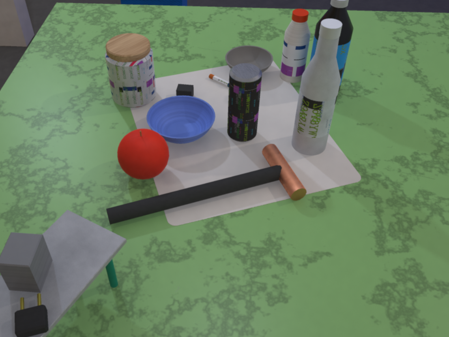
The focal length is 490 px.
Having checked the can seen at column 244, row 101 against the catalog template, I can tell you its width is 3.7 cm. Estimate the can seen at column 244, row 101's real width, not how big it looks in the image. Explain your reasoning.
Physical size = 3.7 cm (from the question)
No estimate is needed, so the answer is 3.7 cm.
